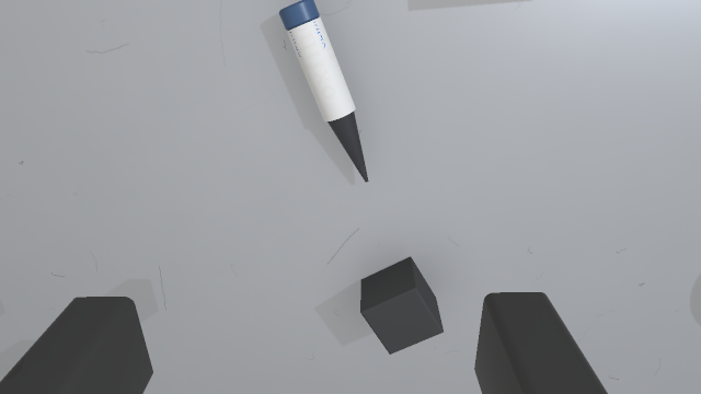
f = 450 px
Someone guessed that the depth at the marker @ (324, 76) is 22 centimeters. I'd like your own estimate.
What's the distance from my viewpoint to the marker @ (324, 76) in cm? About 22.9 centimeters
